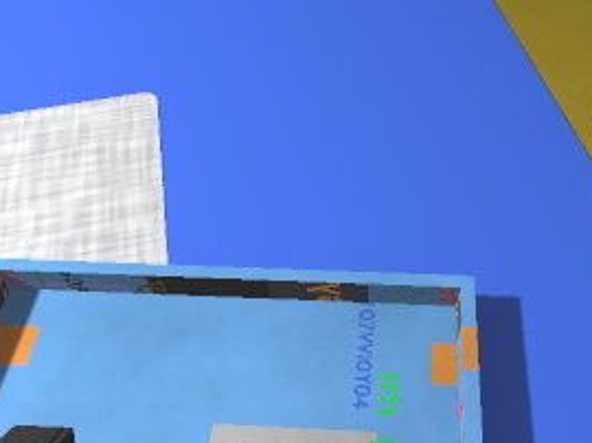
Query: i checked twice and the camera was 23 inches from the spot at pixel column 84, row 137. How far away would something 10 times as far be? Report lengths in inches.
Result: 230
